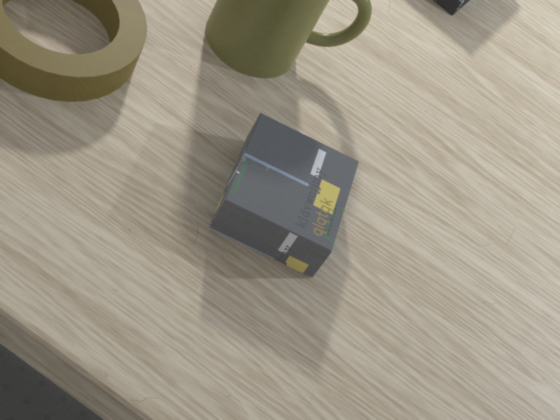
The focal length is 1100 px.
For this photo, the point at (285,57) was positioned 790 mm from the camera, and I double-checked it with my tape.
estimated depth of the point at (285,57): 790 mm.
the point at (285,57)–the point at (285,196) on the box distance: 136 mm.
